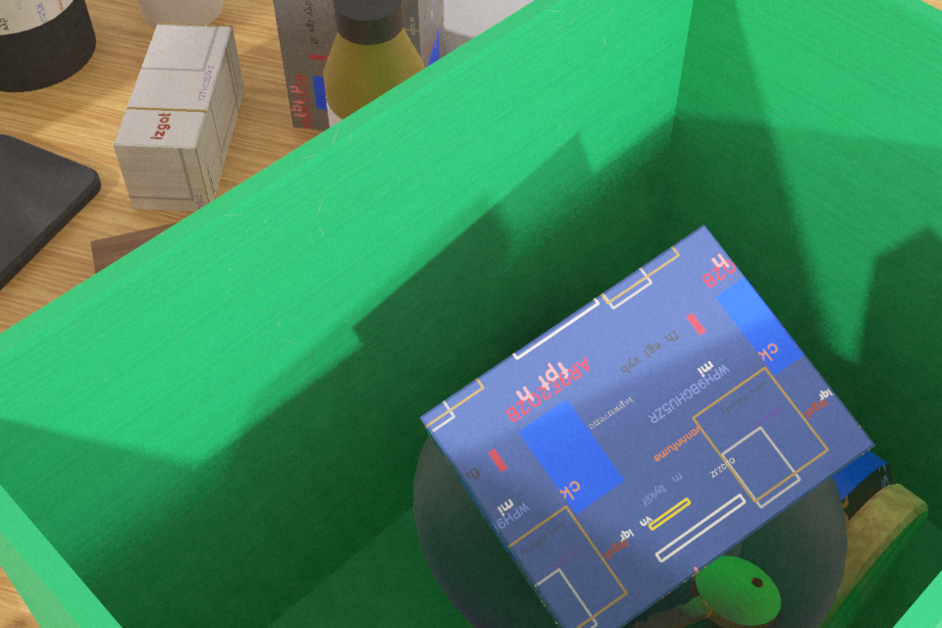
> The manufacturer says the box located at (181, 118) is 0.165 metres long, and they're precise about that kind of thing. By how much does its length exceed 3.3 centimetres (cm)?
Going by the figure you gave, it's 13.2 centimetres.
